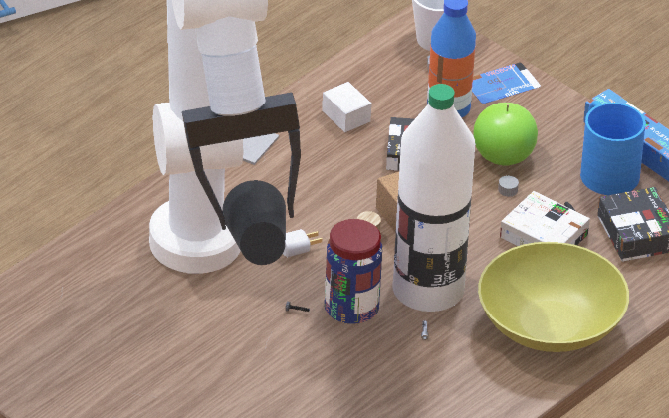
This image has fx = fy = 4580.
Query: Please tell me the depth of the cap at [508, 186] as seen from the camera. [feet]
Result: Around 18.8 feet.
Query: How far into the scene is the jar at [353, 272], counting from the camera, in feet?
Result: 18 feet from the camera.
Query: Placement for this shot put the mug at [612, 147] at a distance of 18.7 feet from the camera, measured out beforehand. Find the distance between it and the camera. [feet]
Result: 18.7 feet from the camera.
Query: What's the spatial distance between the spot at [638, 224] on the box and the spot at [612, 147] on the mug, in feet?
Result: It comes to 0.3 feet.
